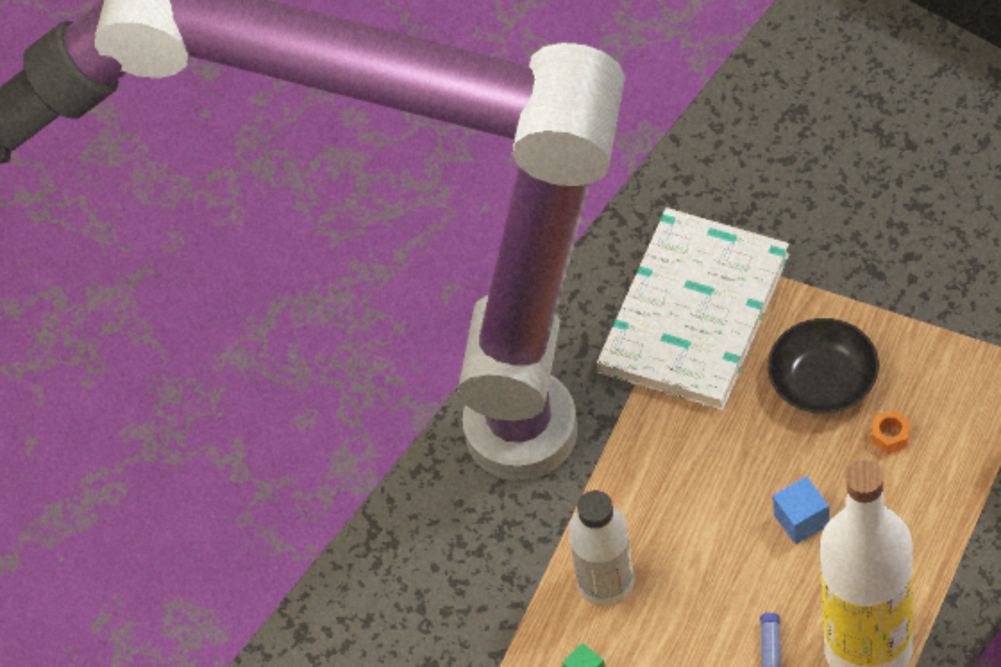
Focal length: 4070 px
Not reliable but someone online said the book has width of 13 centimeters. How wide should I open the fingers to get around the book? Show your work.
Depth: about 367.5 cm
Endpoints: (632, 282), (752, 334)
Size in pixels = sqrt((752 - 632)^2 + (334 - 282)^2) = 131 px
Physical size = depth * size in pixels / focal length = 367.5 * 131 / 4070 = 11.8 cm
